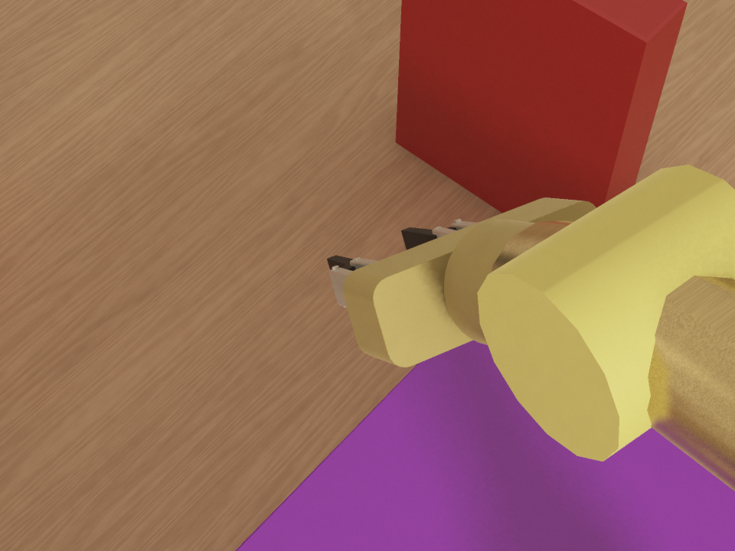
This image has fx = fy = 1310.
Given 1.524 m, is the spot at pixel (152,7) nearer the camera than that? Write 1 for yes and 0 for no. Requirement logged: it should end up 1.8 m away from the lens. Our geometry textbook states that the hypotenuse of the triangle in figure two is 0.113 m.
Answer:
0
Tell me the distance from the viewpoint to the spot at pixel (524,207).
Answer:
0.756 m
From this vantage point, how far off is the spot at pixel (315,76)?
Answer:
2.336 m
